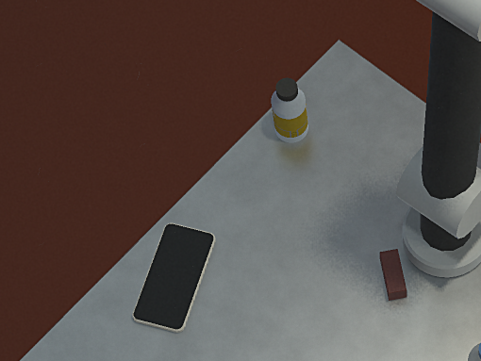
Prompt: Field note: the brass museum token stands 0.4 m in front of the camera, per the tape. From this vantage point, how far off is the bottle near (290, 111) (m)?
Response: It's about 2.8 m away.

